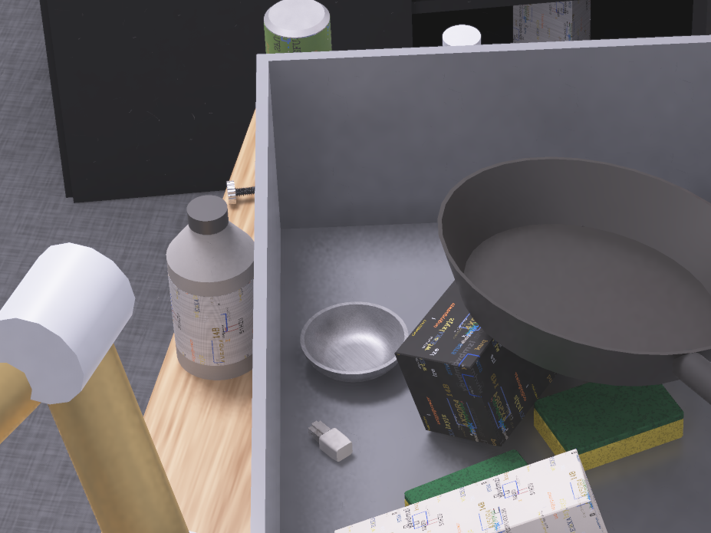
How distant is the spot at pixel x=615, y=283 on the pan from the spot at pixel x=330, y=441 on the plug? 24 cm
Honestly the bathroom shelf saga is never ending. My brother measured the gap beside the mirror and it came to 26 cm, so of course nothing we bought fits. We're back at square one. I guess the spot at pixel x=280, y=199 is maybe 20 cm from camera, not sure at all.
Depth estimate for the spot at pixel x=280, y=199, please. 227 cm
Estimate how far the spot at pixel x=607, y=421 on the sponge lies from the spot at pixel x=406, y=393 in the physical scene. 16 cm
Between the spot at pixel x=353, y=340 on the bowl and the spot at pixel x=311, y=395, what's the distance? 6 cm
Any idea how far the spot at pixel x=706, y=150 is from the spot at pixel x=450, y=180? 20 cm
